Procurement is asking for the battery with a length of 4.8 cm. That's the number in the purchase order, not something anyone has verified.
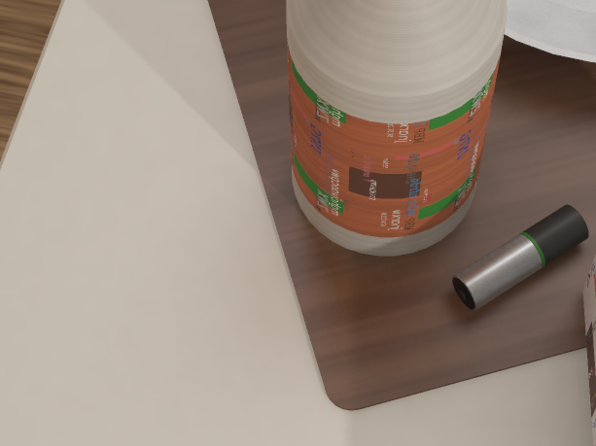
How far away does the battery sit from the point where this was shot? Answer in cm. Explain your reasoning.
Physical span ≈ 5.2 cm
Edges: (459, 296), (582, 218)
Span in the image = sqrt((582 - 459)^2 + (296 - 218)^2) = 146 px
Focal length ≈ 1570 px
Depth = focal length * physical span / span in the image = 1570 * 5.2 / 146 = 55.9 cm
